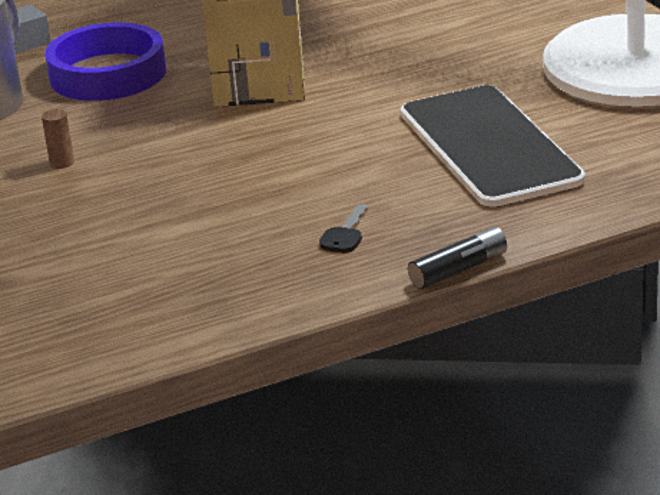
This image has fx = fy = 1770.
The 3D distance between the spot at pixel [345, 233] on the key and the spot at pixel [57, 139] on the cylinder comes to 23.5 cm.
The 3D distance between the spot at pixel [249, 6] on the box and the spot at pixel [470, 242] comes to 29.1 cm.
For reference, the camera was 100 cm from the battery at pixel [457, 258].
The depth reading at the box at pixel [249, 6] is 117.7 cm.
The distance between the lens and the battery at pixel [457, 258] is 100 cm.
